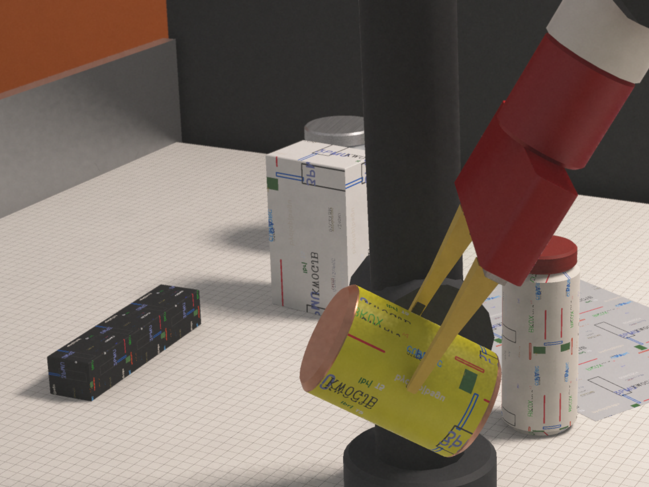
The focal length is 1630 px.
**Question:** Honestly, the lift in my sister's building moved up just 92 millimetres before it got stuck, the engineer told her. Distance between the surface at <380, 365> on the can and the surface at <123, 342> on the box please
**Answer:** 473 millimetres.

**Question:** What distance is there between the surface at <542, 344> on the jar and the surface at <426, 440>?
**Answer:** 267 millimetres.

